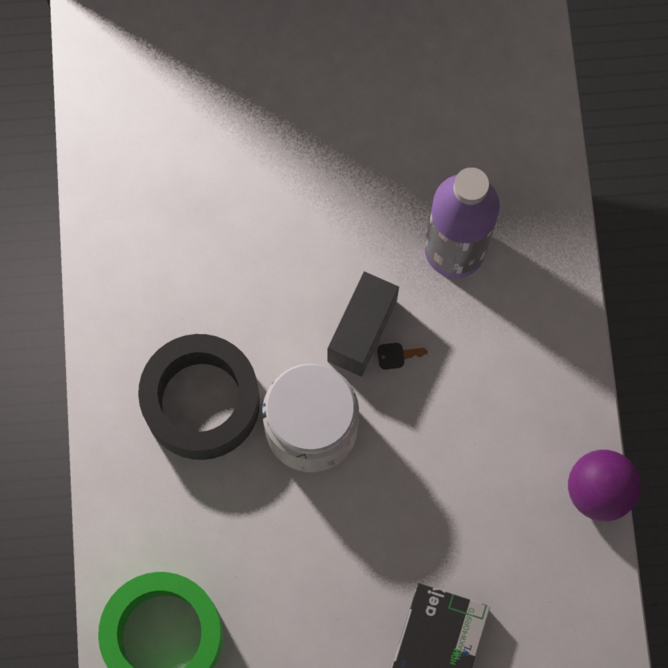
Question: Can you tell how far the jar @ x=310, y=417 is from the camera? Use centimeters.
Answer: 150

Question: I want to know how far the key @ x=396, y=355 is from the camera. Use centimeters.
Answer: 161

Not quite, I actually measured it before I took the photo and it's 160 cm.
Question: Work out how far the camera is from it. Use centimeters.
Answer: 160

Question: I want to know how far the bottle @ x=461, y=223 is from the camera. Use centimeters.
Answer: 148

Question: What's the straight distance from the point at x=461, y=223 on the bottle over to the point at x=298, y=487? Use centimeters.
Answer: 30

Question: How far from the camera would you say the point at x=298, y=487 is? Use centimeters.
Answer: 157

